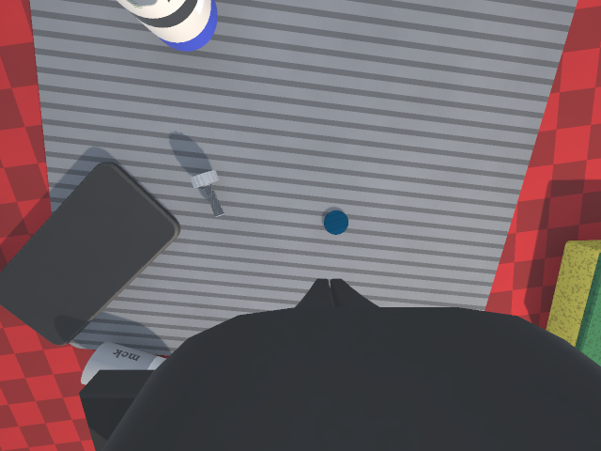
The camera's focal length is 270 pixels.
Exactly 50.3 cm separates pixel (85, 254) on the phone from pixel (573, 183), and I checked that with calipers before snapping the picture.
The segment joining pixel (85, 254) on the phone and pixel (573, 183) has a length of 50.3 cm.
